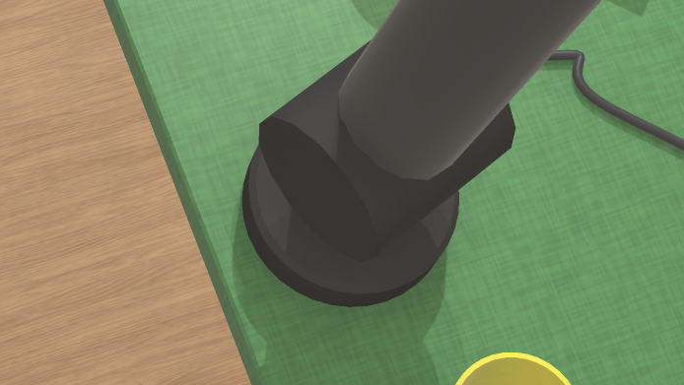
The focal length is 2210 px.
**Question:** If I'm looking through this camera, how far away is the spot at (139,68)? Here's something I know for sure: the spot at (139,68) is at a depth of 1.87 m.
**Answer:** 1.87 m

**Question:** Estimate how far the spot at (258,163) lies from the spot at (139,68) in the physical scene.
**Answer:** ~0.15 m

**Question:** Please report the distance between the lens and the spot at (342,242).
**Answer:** ~1.7 m

